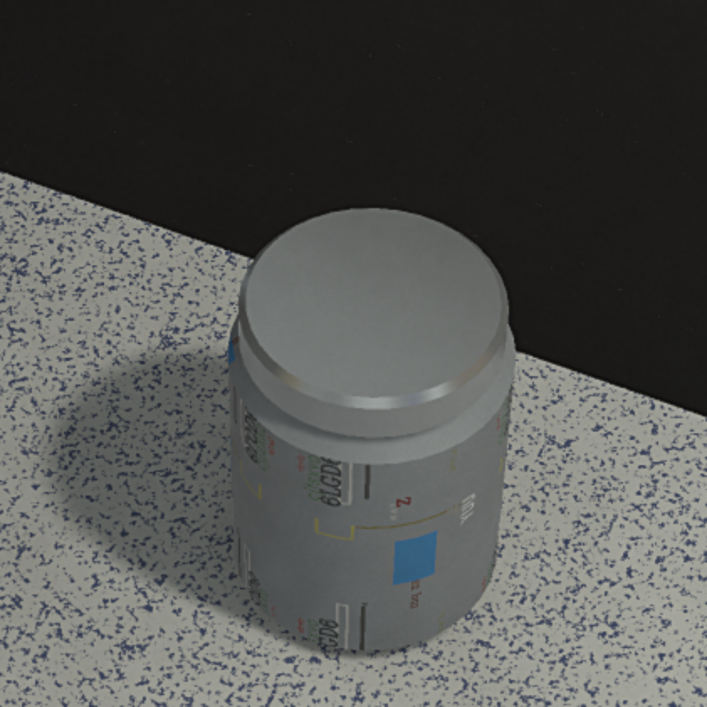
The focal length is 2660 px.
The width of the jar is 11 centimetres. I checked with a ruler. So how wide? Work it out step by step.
Actual size = 11.0 cm (as stated)
So the width is 11.0 cm.
